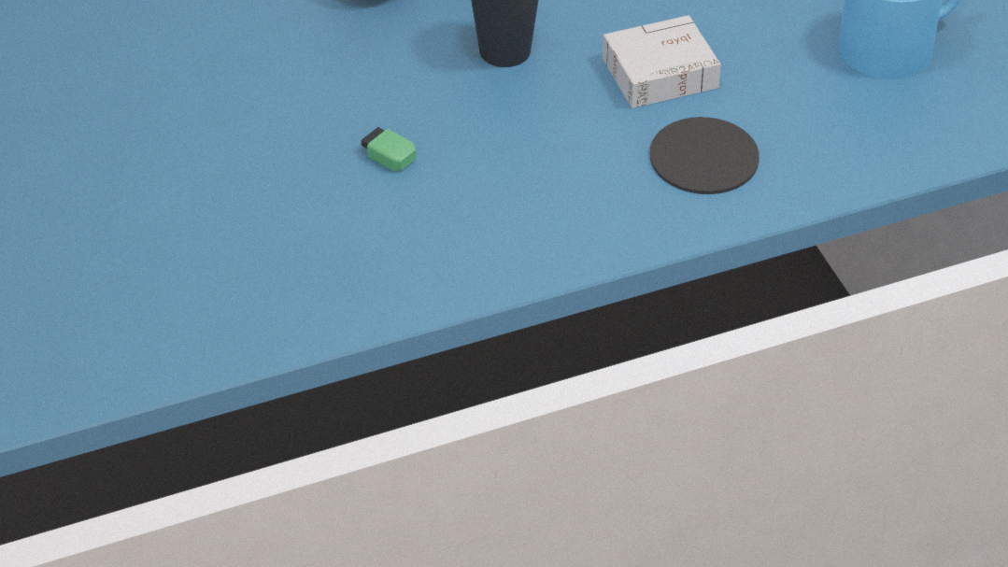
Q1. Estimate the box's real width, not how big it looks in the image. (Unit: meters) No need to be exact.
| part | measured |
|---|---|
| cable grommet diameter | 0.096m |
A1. 0.1

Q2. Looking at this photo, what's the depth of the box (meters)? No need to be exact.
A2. 1.9

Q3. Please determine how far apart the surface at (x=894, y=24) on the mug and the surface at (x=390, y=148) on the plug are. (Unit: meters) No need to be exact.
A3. 0.5

